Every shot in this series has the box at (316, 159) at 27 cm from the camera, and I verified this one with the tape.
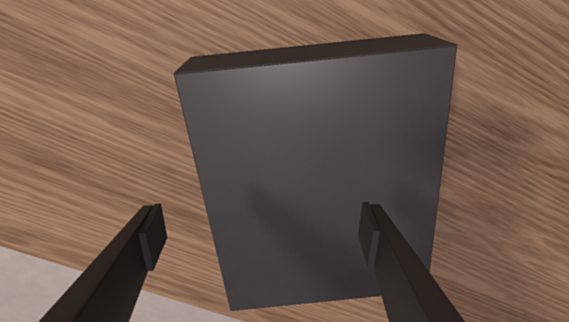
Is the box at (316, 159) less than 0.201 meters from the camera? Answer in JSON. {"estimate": false}
